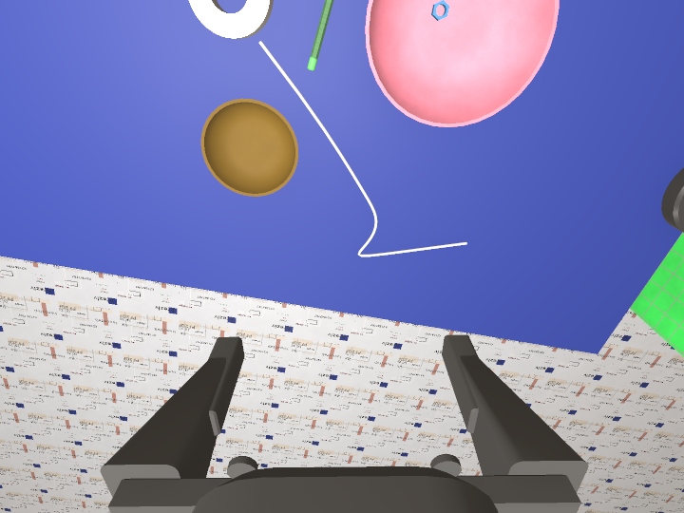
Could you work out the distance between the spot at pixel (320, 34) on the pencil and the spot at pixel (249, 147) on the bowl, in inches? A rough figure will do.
5 in
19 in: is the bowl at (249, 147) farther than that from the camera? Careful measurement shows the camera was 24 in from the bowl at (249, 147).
yes
